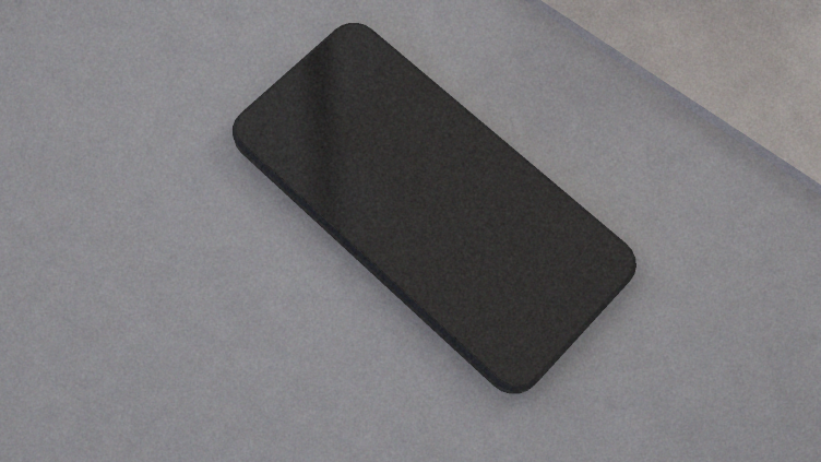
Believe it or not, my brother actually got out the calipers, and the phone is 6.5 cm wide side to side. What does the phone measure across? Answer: 6.5 cm.
